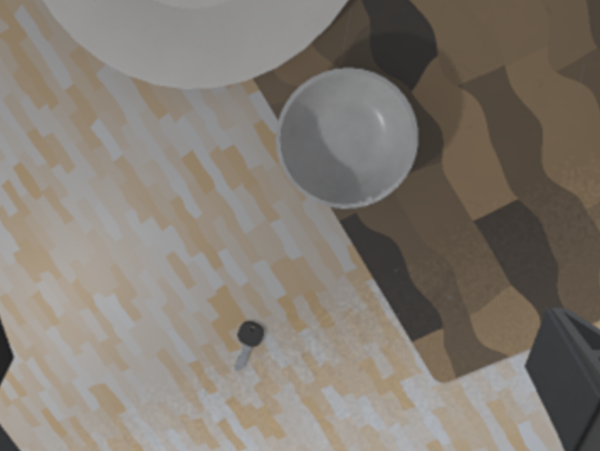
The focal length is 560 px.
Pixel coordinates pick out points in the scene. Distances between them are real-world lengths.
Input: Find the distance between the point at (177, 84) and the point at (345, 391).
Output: Estimated: 28 cm.
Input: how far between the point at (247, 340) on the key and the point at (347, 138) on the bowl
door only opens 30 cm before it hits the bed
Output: Around 18.5 cm.
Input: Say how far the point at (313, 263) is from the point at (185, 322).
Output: approx 12.3 cm
